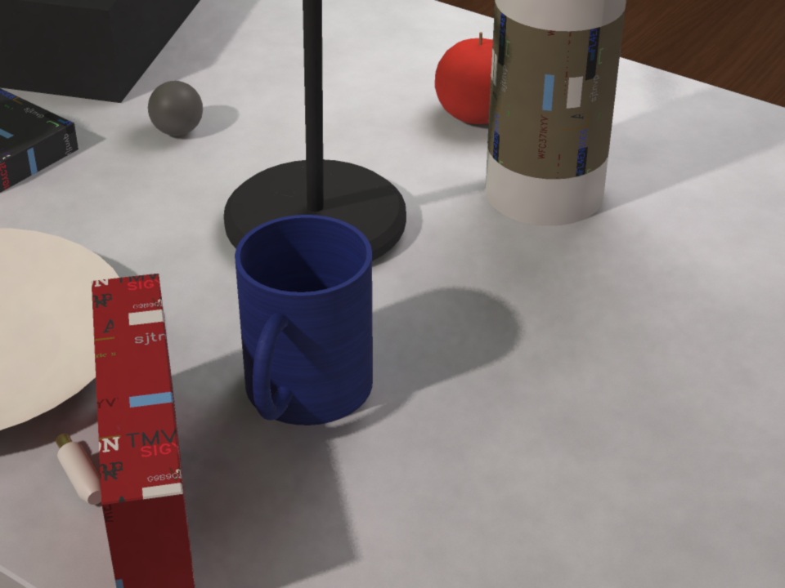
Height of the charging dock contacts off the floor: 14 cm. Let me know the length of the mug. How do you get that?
Distance from the camera ≈ 84.7 cm
Edges: (302, 215), (305, 424)
Size in pixels = √((305 − 302)² + (424 − 215)²) = 209 px
Focal length ≈ 1410 px
Real size = distance from the camera × size in pixels / focal length = 84.7 × 209 / 1410 = 12.6 cm
